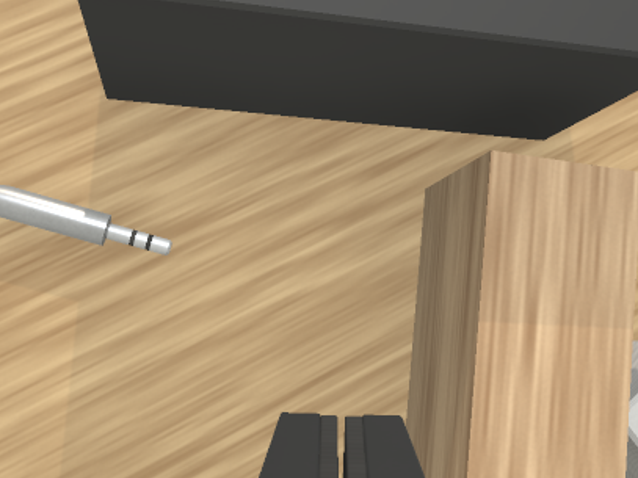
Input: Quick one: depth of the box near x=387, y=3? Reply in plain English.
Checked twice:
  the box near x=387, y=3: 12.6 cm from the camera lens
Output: Seen from the camera, the box near x=387, y=3 lies at a depth of 12.6 cm.
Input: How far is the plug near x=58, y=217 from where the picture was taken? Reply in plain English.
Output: The distance from the camera to the plug near x=58, y=217 is 16.1 cm.
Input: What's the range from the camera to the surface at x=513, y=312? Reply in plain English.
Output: The surface at x=513, y=312 has a depth from the camera of 14.2 cm.
